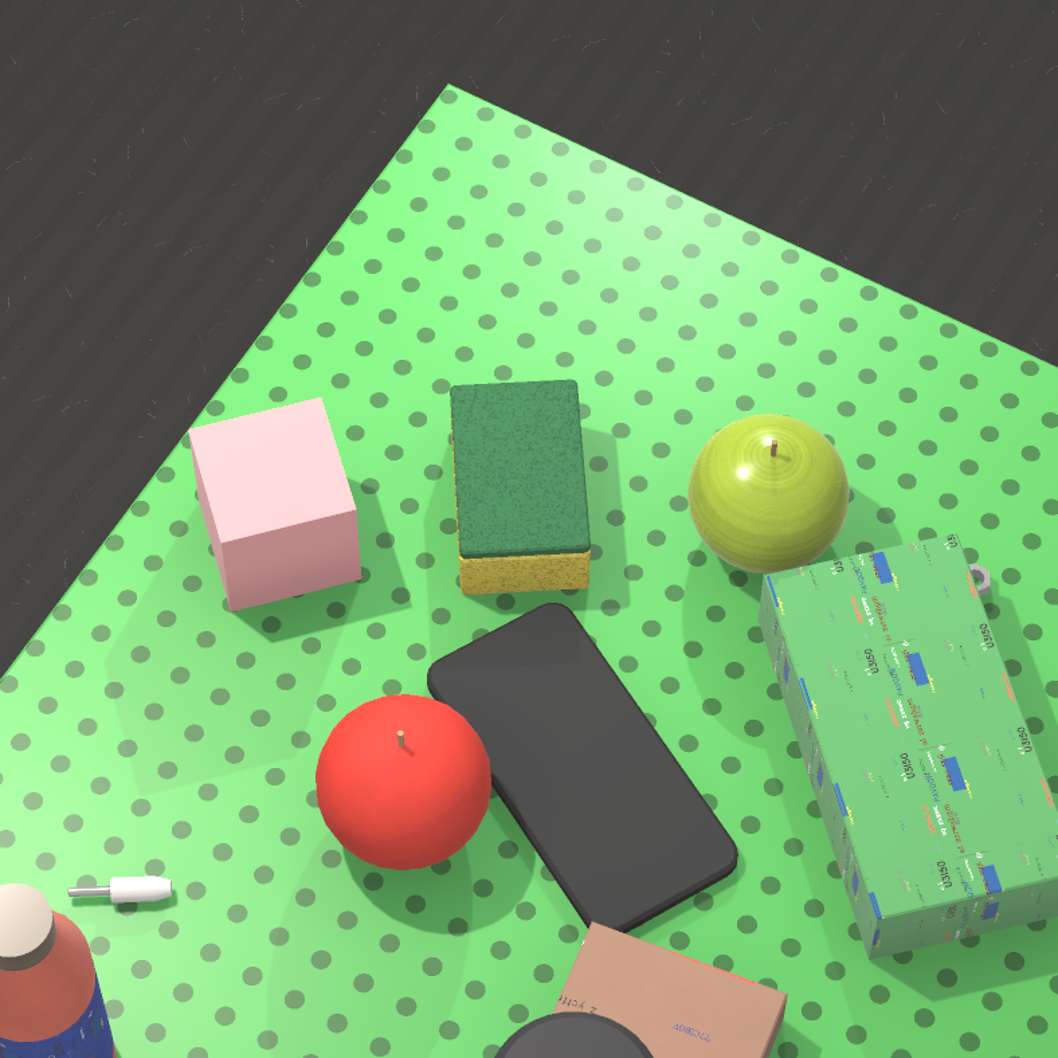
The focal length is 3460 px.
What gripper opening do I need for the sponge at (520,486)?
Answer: 0.06 m
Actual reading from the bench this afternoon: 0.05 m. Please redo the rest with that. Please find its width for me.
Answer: 0.05 m
